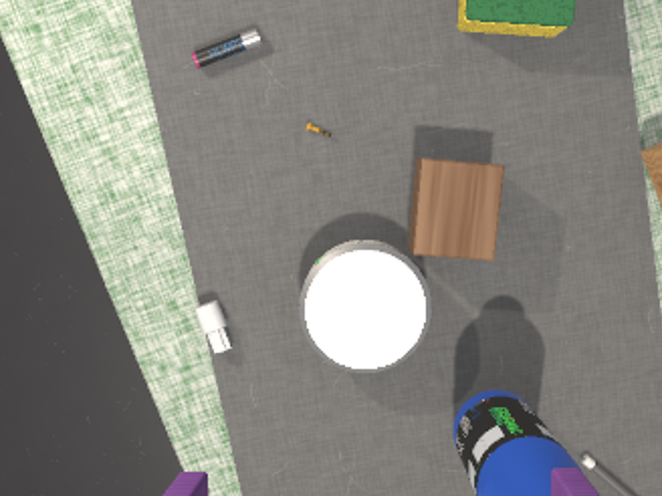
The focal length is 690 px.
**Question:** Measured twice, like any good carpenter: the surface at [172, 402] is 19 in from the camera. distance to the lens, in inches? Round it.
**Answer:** 19

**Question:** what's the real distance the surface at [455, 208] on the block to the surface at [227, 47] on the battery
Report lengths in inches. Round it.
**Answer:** 7

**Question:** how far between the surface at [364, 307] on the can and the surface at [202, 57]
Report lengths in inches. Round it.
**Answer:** 7

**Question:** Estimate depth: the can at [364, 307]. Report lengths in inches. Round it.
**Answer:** 17

